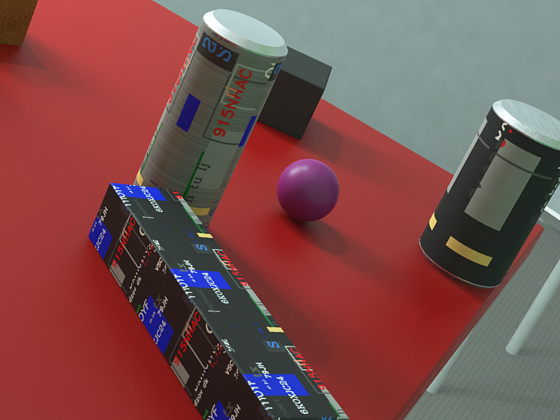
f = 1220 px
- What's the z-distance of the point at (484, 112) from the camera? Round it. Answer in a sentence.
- Measured from the camera, the point at (484, 112) is 348 centimeters away.
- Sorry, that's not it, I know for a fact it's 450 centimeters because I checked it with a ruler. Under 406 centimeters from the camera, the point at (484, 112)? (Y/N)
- N
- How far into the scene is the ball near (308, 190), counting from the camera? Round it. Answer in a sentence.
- The distance between the lens and the ball near (308, 190) is 105 centimeters.
